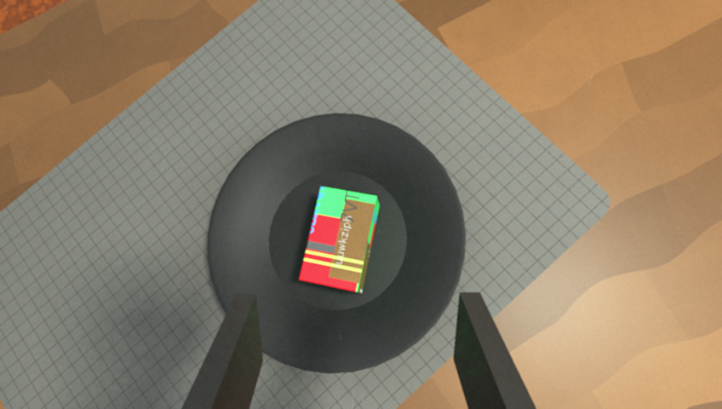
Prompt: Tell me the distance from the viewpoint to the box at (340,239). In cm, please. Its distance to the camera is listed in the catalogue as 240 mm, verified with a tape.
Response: 24 cm

